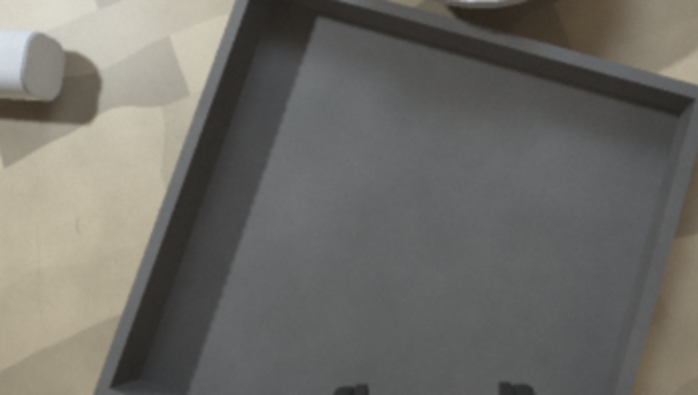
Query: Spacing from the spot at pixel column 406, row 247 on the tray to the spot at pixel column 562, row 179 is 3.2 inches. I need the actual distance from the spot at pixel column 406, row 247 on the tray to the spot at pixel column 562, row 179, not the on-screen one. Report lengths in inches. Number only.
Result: 3.2
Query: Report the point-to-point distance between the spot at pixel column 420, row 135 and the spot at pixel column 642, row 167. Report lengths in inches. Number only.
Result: 4.2
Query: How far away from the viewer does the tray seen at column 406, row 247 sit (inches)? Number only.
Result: 14.2
